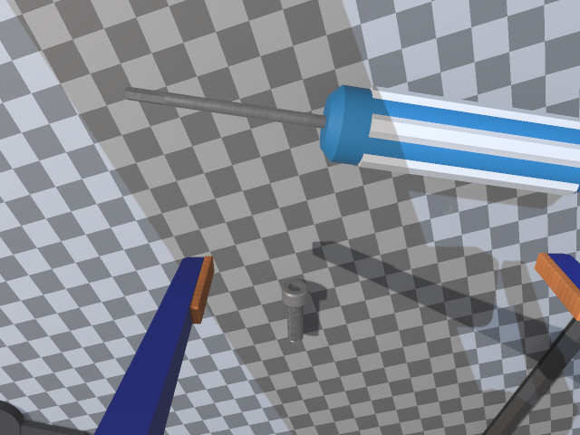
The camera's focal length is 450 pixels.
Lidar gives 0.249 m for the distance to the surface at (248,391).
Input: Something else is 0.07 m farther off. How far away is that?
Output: That would be 0.319 m.
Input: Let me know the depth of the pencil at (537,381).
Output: It's 0.234 m away.
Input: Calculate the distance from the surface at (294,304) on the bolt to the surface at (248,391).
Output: I get 0.079 m.
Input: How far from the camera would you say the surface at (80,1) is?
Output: It's 0.151 m away.
